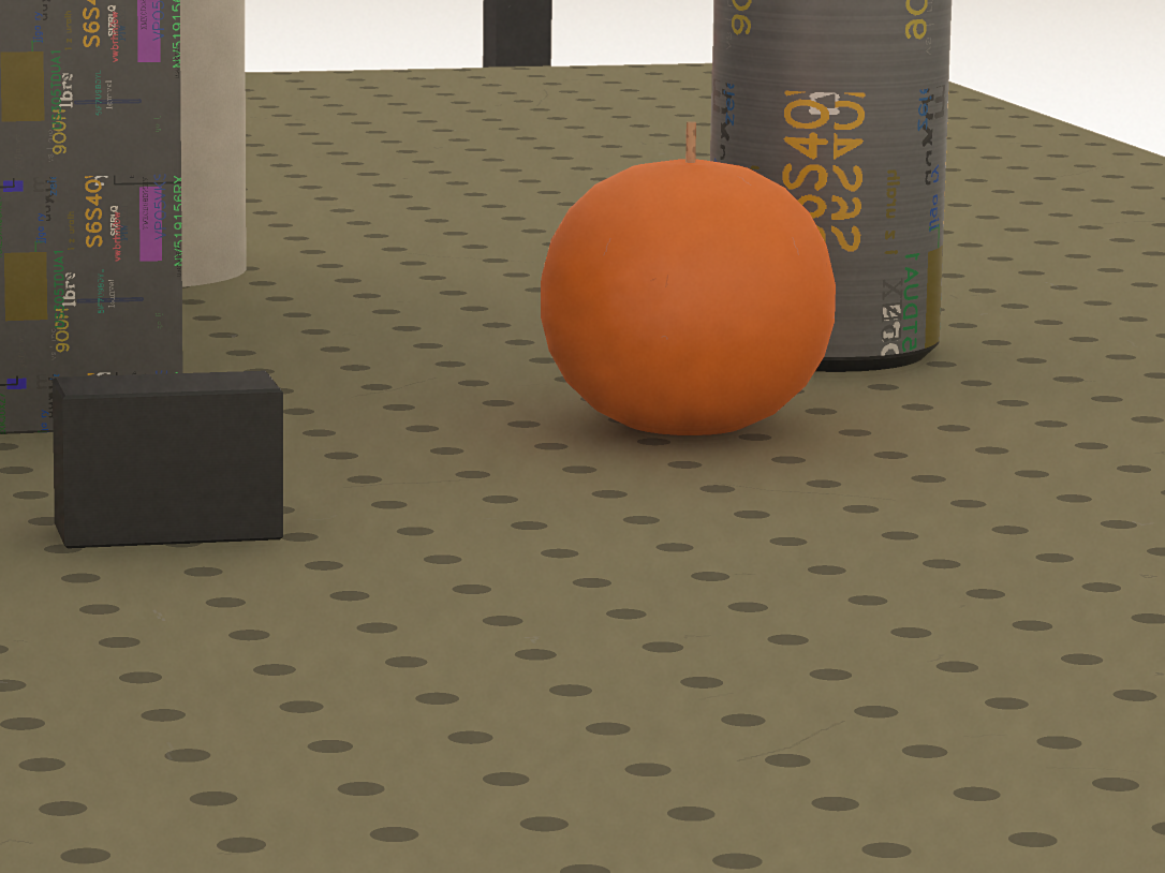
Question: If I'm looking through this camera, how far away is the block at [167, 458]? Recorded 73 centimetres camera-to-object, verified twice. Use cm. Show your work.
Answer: Depth: about 73.0 cm, as given
There's nothing to calculate: the depth is 73.0 cm.
